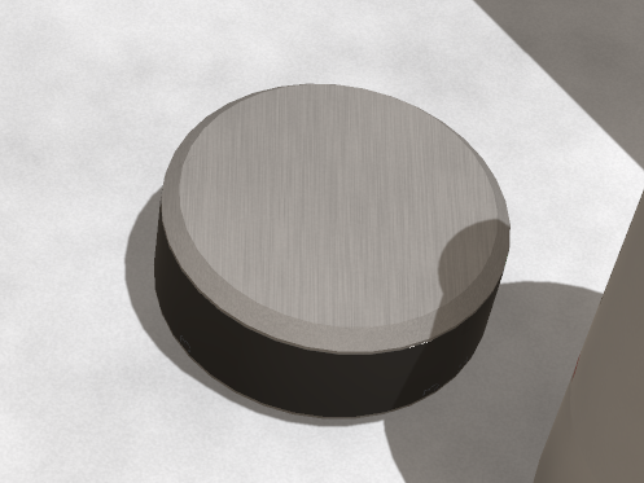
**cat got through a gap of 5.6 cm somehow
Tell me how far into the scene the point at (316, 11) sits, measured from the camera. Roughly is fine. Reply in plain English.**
Along the camera's viewing axis, the point at (316, 11) is 57 cm out.

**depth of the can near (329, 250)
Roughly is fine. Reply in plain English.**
Relative to the camera, the can near (329, 250) sits at a depth of 46 cm.

